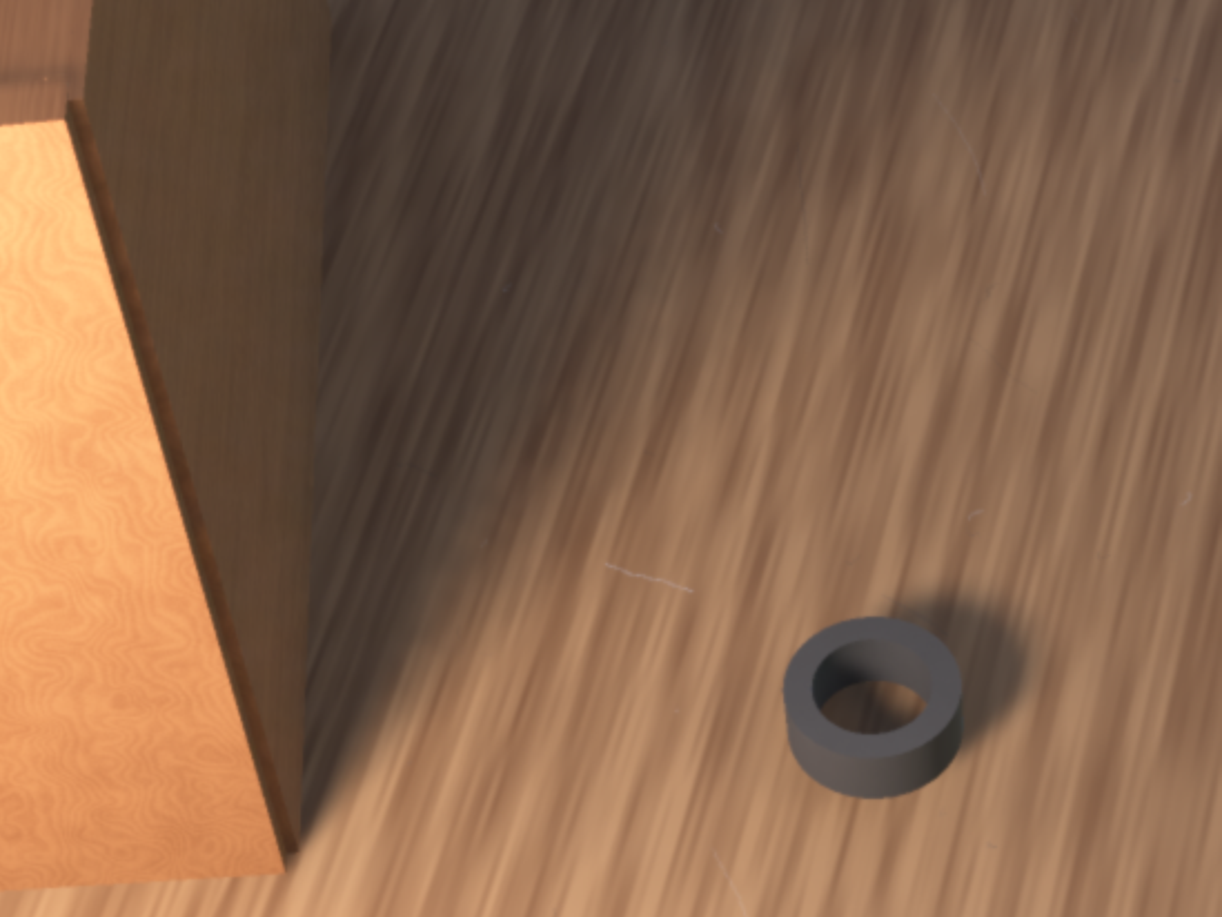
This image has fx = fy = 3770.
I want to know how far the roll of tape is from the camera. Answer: 1003 mm.
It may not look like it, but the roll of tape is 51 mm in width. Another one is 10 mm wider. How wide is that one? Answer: 61 mm.
